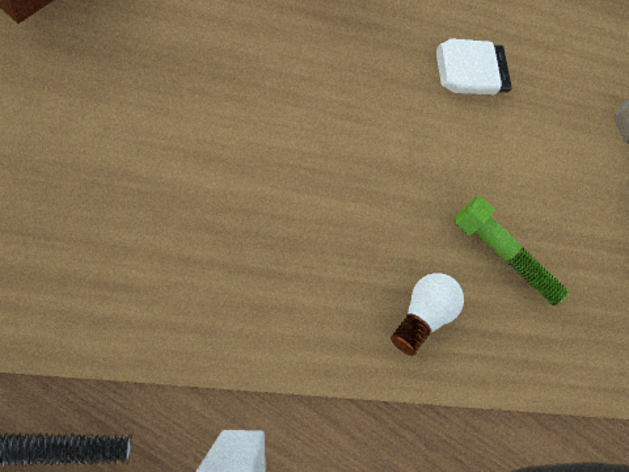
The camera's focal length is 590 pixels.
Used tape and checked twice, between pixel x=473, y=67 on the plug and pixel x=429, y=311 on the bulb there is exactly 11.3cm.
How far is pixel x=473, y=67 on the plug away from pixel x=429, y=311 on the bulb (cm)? 11.3cm.
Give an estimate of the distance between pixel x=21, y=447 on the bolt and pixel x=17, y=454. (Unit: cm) 0.2cm.
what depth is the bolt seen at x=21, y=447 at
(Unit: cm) 17.1cm.
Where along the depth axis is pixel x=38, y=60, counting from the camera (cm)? 21.4cm.
